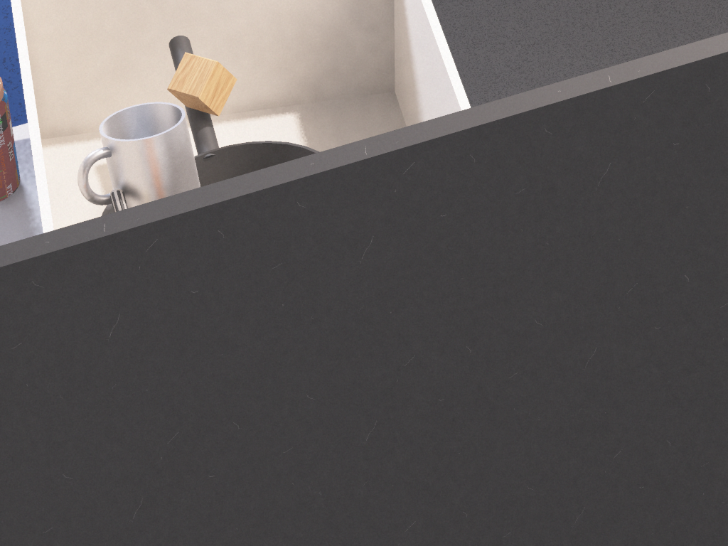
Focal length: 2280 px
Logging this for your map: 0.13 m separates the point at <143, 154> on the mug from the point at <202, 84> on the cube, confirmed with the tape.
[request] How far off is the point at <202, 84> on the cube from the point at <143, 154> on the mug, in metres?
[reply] 0.13 m.
